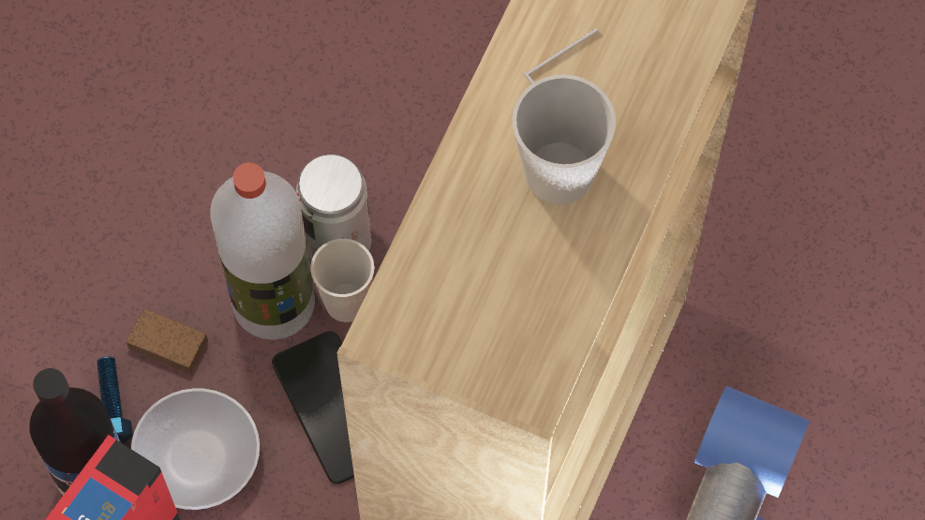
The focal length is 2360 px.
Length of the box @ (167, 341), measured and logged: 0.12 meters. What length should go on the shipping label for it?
0.12 meters
